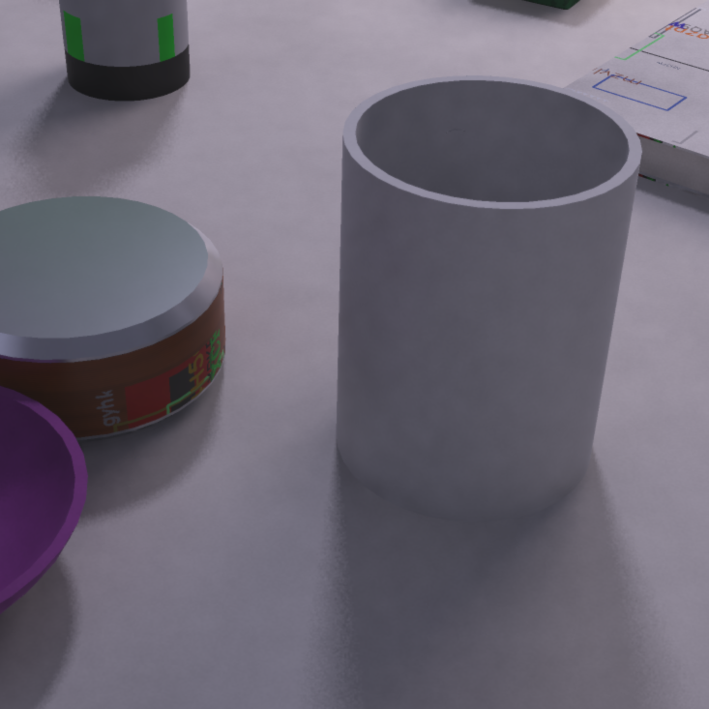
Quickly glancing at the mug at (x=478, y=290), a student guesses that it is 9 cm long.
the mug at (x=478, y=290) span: 11.5 cm
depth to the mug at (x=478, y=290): 30.4 cm
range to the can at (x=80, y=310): 35.8 cm
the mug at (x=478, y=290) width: 6.8 cm
